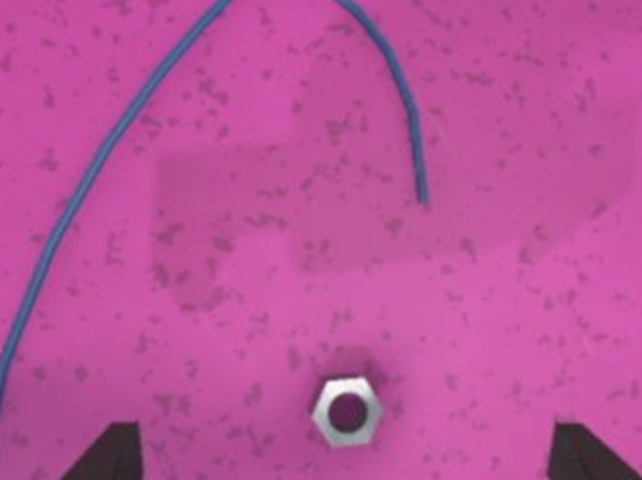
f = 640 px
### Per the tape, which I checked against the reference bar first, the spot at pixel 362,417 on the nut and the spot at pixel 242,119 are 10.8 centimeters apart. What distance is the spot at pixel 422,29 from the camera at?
Approximately 22.9 centimeters.

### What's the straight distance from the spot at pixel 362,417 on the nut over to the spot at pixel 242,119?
10.8 centimeters.

